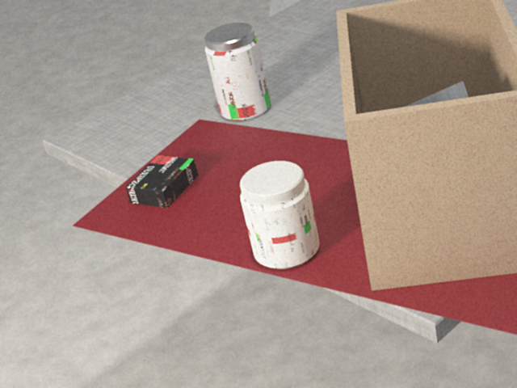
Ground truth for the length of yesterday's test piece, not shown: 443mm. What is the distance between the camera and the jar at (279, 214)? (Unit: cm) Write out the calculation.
True size ≈ 12.8 cm
Edges: (268, 163), (289, 267)
Apparent size = sqrt((289 - 268)^2 + (267 - 163)^2) = 106 px
Focal length ≈ 920 px
Depth = focal length * true size / apparent size = 920 * 12.8 / 106 = 111.1 cm
